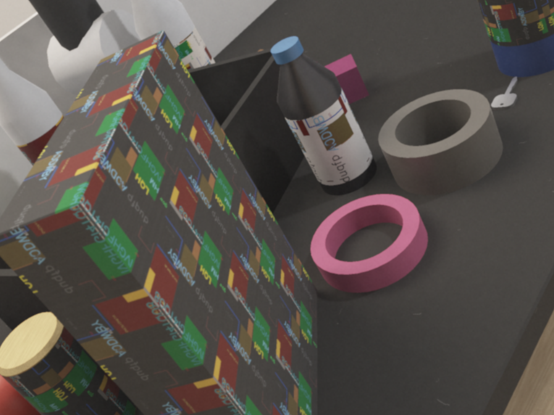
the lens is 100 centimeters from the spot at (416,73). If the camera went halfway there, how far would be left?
50 centimeters
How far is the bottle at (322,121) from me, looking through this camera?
77.8 centimeters
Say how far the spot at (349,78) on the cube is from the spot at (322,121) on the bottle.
24.5 centimeters
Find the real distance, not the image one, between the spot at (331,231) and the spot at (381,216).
6.1 centimeters
